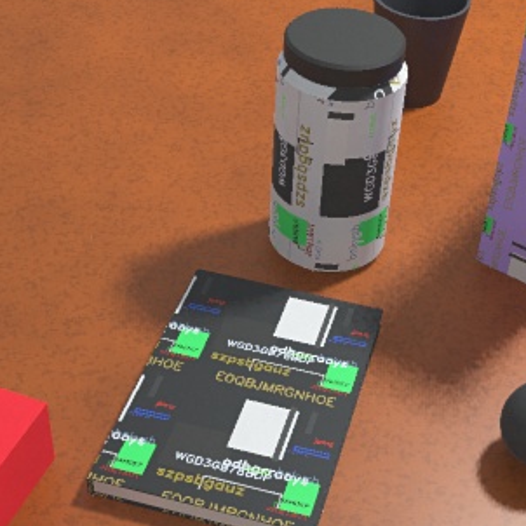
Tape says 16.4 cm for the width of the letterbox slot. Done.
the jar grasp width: 7.2 cm.
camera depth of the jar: 63.9 cm.
